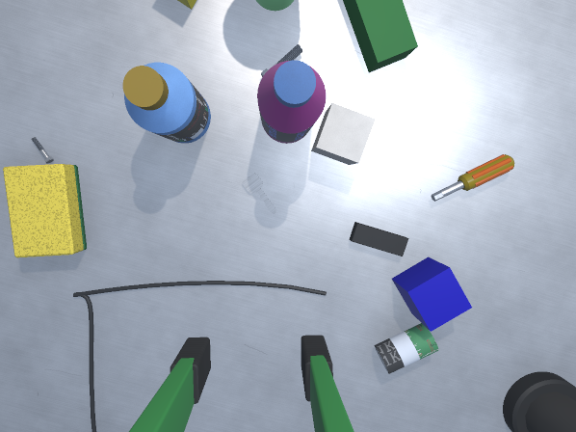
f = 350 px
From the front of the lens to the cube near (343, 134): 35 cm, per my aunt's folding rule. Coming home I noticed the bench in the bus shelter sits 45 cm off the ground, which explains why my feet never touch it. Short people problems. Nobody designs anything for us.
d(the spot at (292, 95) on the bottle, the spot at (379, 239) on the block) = 20.9 cm
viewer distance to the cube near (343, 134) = 35 cm
